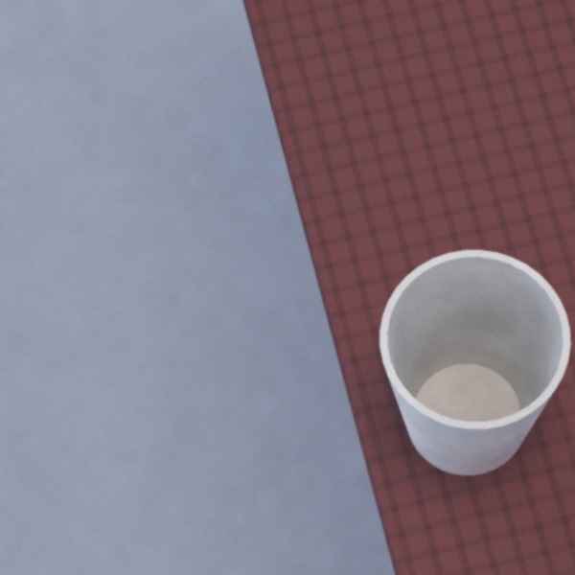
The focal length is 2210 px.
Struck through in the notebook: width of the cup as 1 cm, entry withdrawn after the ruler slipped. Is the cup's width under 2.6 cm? No.
